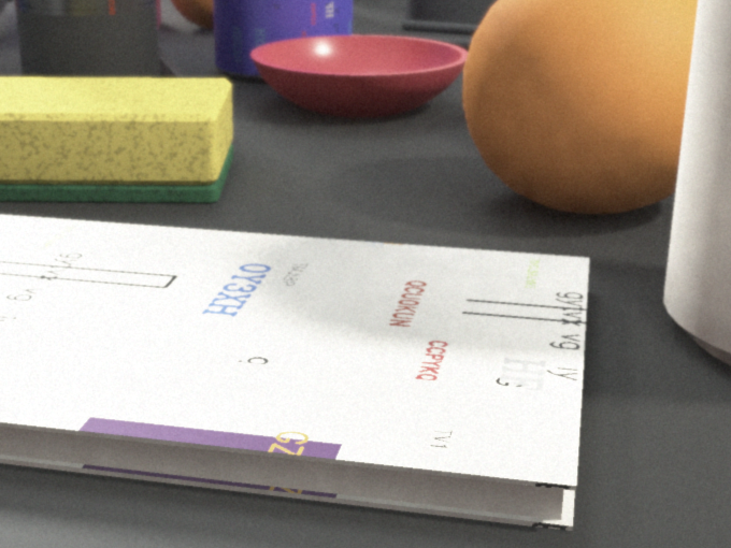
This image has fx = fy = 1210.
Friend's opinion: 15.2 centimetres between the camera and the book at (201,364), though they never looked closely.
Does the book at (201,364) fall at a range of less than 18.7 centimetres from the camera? No
